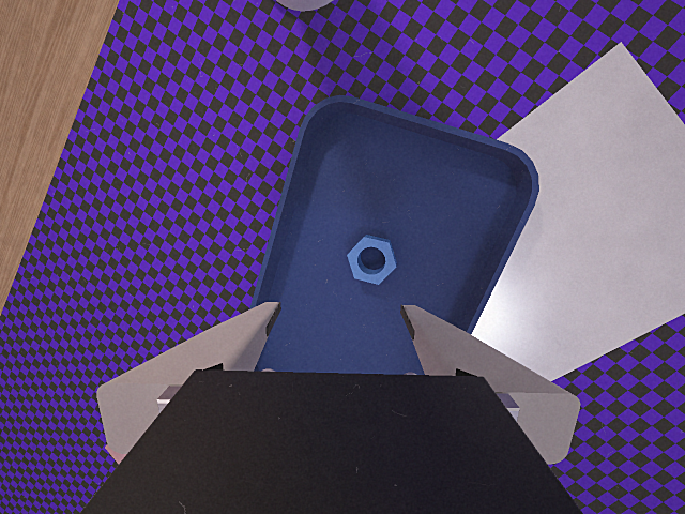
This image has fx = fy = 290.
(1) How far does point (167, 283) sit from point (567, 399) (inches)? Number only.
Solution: 14.2
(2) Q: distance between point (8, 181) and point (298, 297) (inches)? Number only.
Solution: 87.3
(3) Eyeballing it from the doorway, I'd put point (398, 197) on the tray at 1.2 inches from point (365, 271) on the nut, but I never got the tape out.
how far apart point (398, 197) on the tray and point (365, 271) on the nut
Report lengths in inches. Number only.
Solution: 2.8
